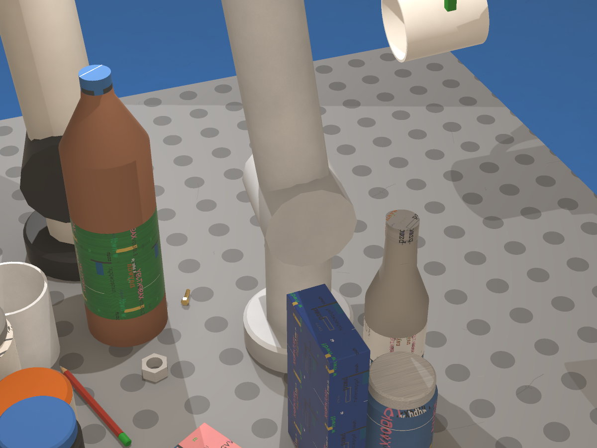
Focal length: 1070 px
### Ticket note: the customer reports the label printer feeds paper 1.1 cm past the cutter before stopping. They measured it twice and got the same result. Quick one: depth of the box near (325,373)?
about 89.1 cm

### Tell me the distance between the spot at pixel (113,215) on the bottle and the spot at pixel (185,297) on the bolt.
about 19.1 cm

